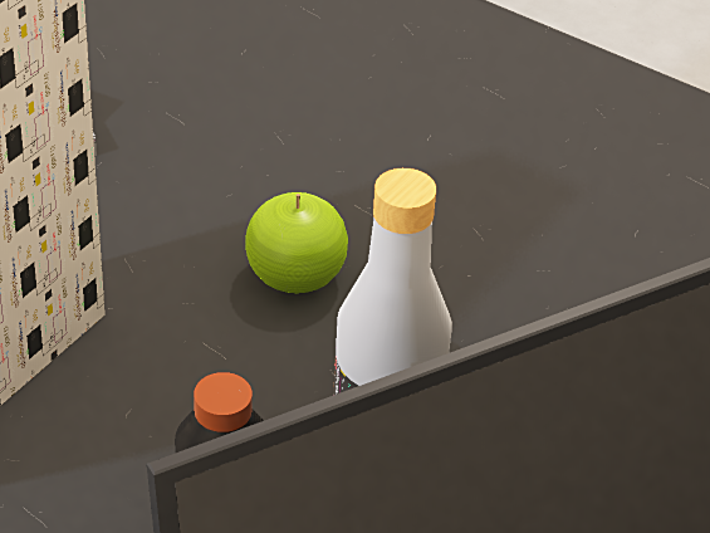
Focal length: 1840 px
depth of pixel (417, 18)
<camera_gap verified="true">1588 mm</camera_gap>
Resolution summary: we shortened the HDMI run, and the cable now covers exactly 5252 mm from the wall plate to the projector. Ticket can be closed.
1588 mm
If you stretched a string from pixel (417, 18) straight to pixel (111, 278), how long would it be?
Approx. 410 mm
